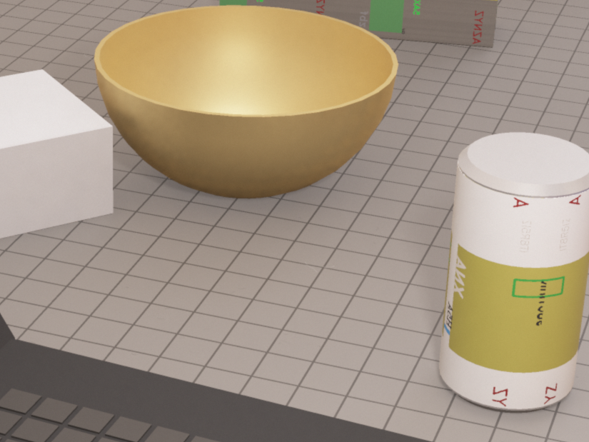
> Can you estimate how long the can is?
around 0.134 m
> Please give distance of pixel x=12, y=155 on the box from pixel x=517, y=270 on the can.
around 0.31 m
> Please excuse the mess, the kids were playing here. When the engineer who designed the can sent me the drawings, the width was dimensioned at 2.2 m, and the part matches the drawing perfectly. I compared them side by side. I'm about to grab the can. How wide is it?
2.2 m can't be right. It looks like about 0.065 m.
